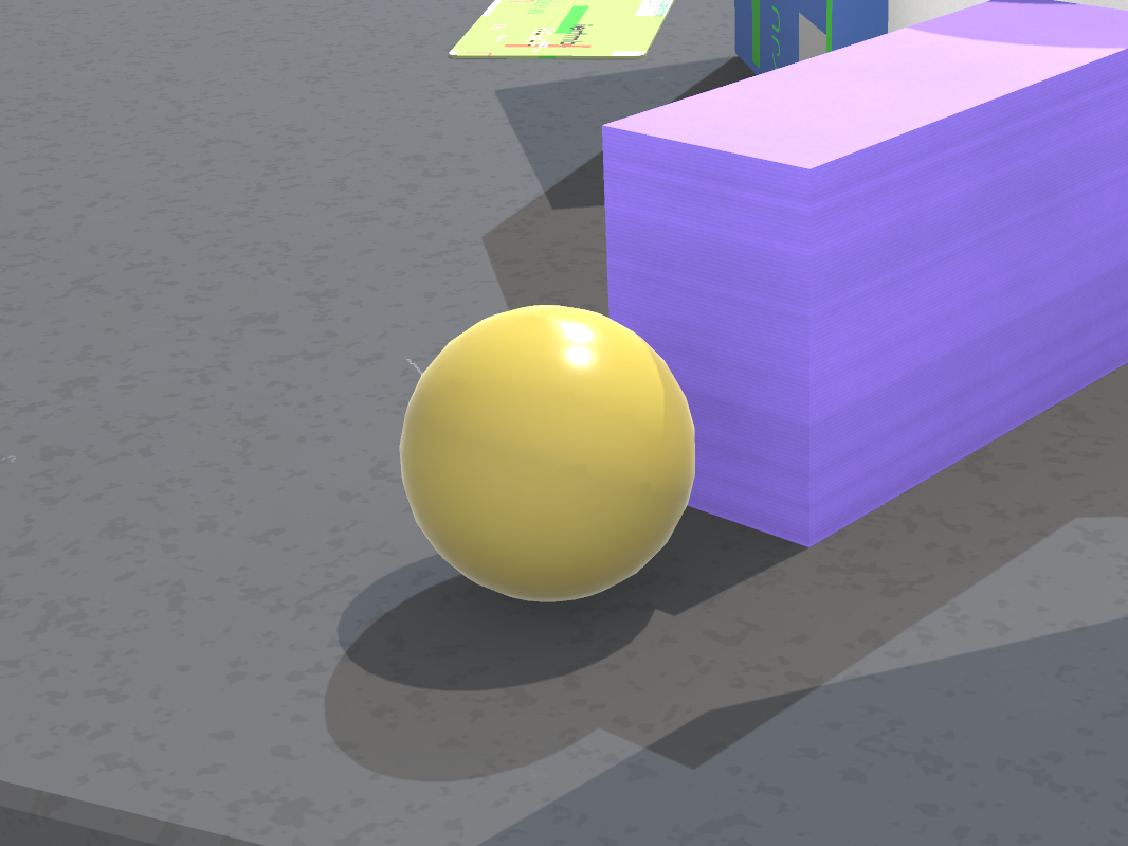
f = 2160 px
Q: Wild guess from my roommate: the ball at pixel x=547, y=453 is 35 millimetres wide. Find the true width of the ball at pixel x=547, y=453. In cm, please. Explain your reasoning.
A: Distance ≈ 28.3 cm
Edges: (400, 453), (694, 453)
Apparent size = 694 − 400 = 294 px
Physical size = distance × apparent size / focal length = 28.3 × 294 / 2160 = 3.9 cm
